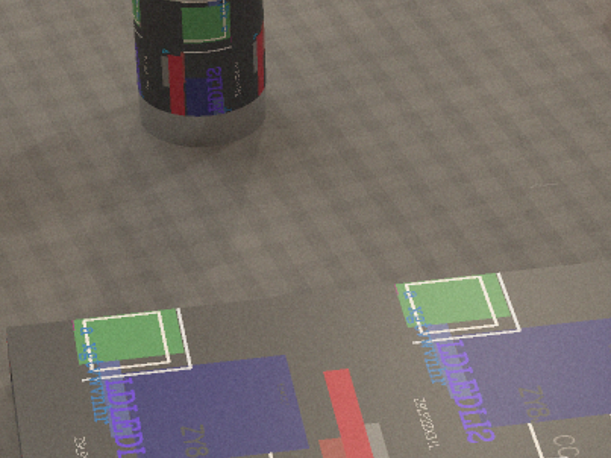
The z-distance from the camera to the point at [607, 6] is 53.4 inches.
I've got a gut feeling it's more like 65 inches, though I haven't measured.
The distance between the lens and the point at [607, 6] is 53.4 inches.
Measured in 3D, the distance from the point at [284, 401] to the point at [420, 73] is 10.5 inches.
